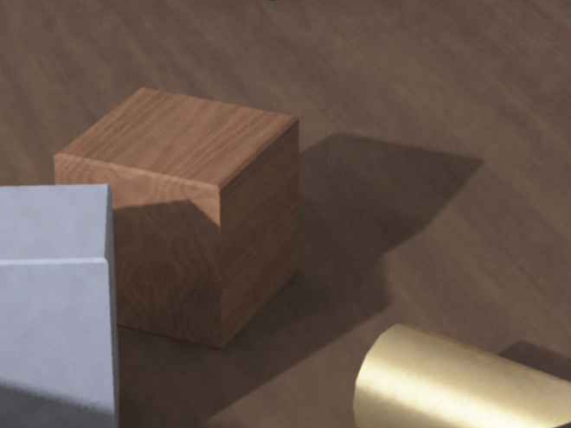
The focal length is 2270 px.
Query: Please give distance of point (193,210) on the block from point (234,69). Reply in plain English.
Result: roughly 17.3 centimeters
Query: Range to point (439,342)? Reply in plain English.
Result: 49.9 centimeters or so.
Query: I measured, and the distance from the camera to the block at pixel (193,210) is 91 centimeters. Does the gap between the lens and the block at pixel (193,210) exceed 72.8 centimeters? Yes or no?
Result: Yes
